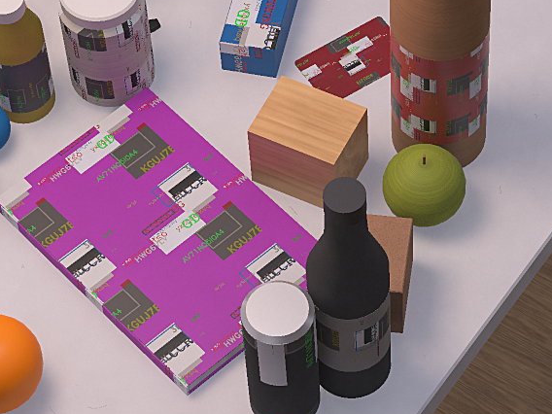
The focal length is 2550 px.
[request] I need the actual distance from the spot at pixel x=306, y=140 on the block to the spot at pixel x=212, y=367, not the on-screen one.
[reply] Roughly 0.19 m.
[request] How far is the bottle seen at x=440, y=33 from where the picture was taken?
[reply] Roughly 1.88 m.
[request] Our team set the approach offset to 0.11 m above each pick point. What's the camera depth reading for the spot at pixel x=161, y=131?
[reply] Roughly 2.05 m.
